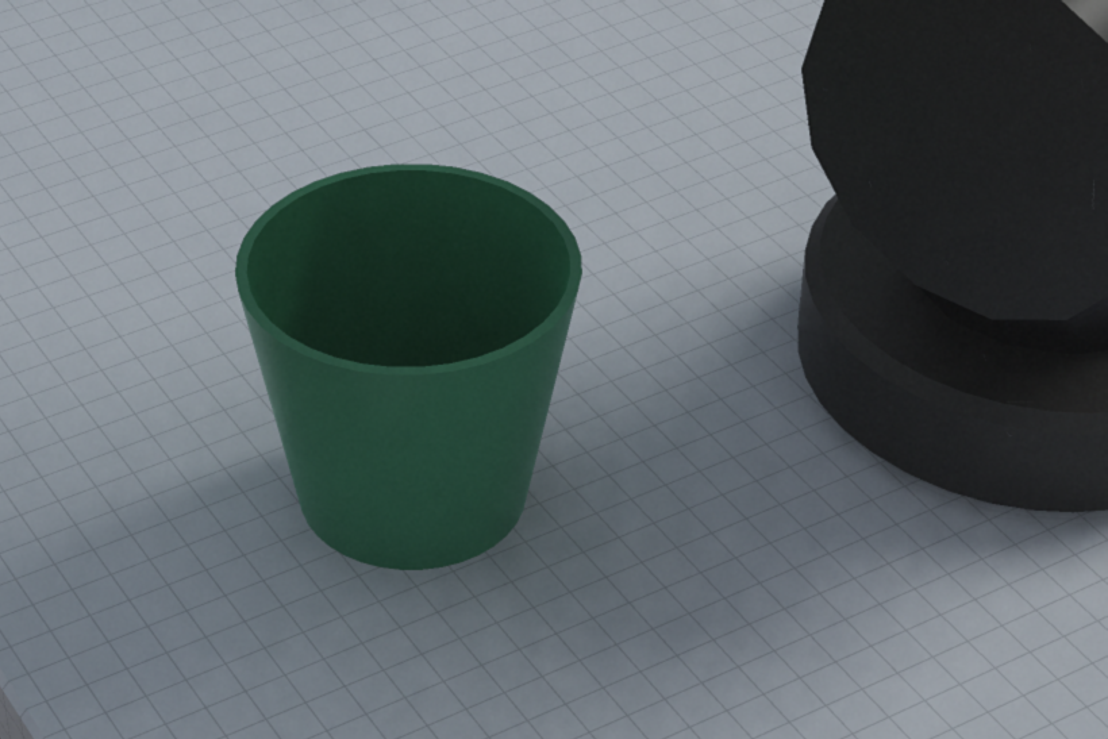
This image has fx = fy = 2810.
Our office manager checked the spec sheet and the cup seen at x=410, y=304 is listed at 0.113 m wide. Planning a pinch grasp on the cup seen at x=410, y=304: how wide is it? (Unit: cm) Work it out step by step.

Actual size ≈ 11.3 cm, as given
There's nothing to calculate: the width is 11.3 cm.
